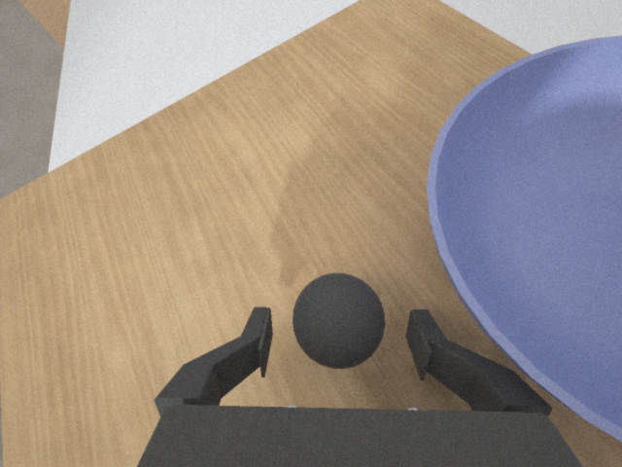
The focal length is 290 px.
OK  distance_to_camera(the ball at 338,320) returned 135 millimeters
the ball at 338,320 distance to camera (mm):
135
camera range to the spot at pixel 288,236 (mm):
212
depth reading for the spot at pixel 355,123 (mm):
245
